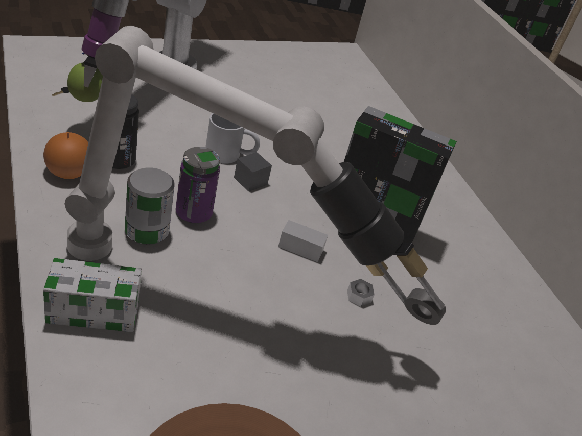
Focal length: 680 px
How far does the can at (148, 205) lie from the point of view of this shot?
1.058 meters
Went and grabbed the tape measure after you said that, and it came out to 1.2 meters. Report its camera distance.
1.2 meters
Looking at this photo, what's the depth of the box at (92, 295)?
1.05 meters
